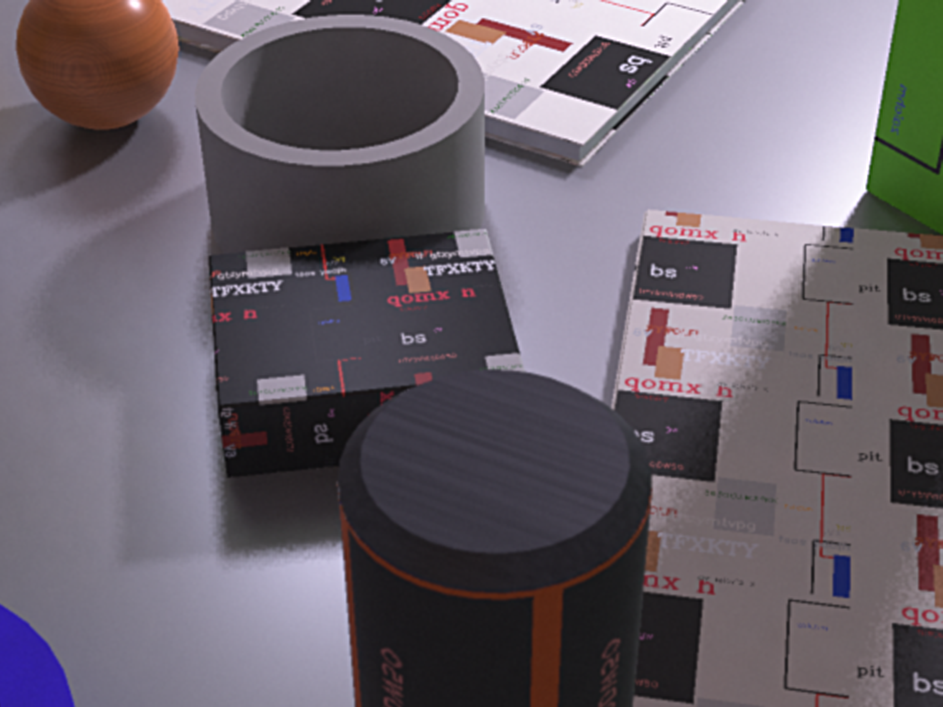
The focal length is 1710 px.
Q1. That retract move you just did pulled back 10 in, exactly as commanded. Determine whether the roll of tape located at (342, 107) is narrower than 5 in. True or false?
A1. True.

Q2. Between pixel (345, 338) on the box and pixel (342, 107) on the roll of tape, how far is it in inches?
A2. 6 in or so.

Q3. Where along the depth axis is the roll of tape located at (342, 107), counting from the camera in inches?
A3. Its depth is about 23 in.

